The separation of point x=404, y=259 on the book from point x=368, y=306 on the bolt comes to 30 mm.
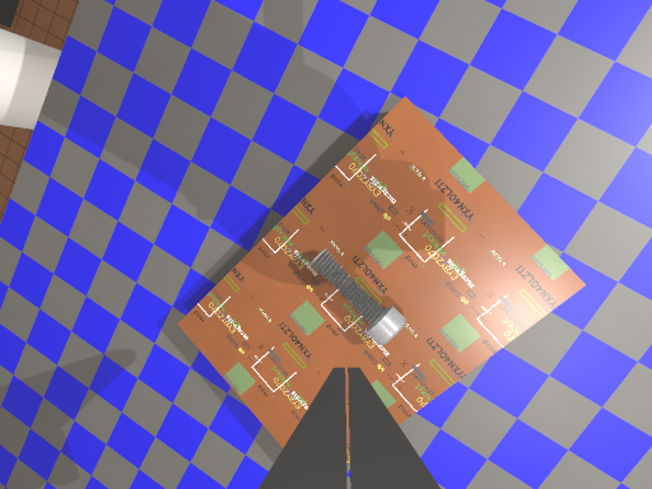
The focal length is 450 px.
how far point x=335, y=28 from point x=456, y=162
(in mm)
100 mm

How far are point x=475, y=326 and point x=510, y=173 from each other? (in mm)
79 mm

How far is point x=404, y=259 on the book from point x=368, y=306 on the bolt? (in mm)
30 mm

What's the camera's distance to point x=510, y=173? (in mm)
228 mm

